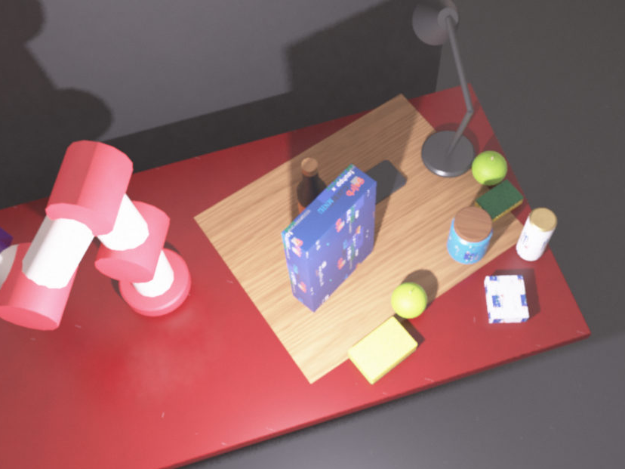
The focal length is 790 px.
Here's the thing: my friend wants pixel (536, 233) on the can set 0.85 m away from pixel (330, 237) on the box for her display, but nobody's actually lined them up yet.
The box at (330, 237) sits 1.36 m from the camera.
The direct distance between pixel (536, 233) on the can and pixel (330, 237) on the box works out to 0.41 m.
